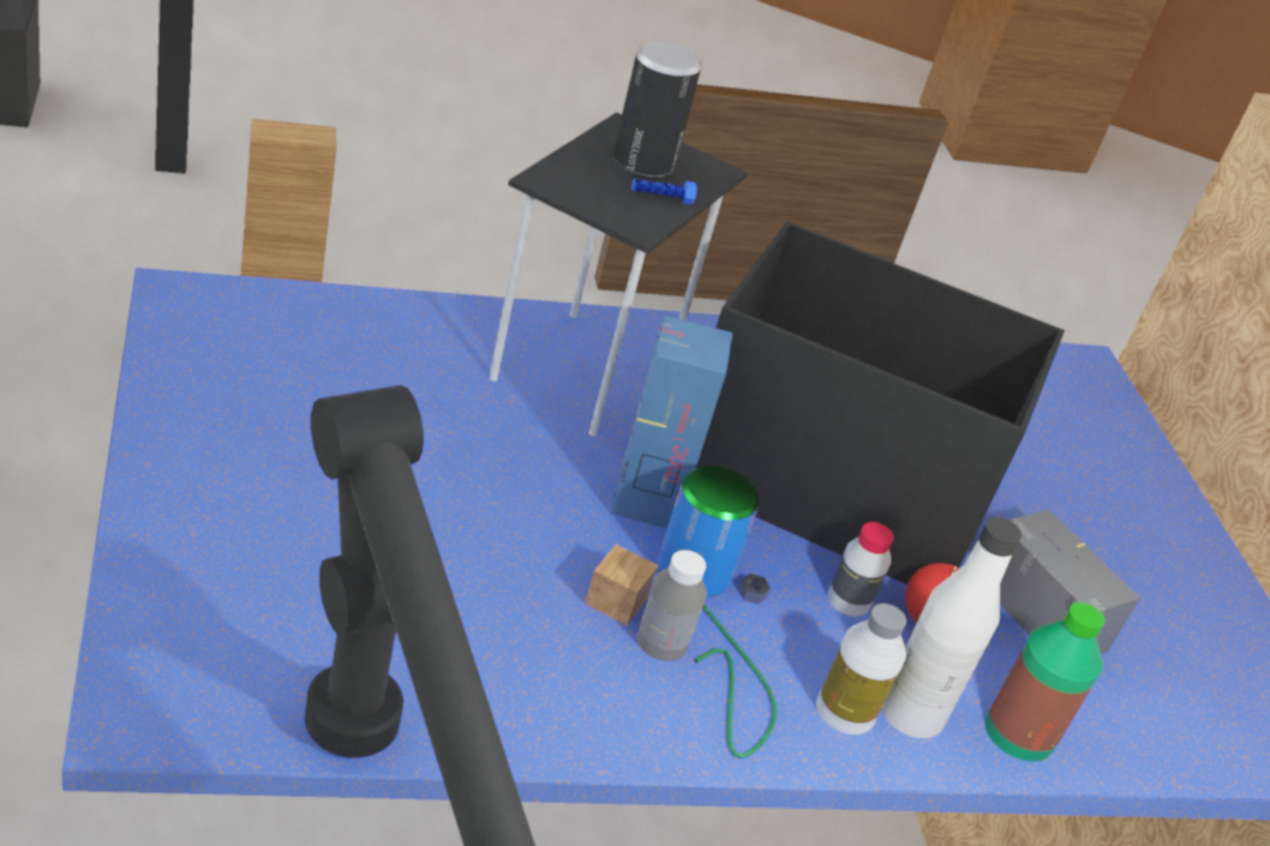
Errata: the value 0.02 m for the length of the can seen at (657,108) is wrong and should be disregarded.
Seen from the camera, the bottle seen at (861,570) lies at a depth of 1.49 m.
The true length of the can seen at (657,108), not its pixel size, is 0.13 m.
